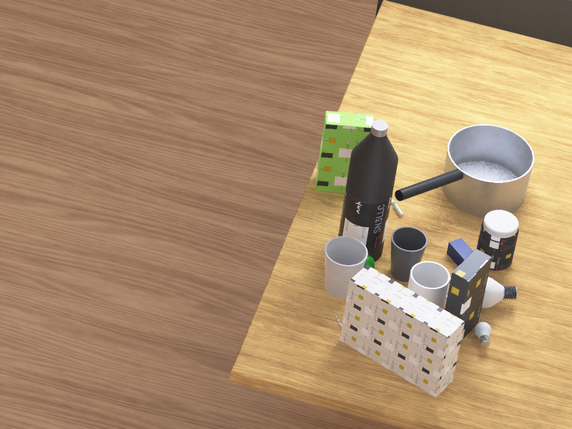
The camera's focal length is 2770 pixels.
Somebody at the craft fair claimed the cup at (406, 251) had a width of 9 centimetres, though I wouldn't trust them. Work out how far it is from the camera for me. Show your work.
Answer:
Real size ≈ 6.0 cm
Edges: (391, 254), (423, 254)
Apparent size = 423 − 391 = 32 px
Distance = focal length × real size / apparent size = 2770 × 6.0 / 32 = 519.4 cm
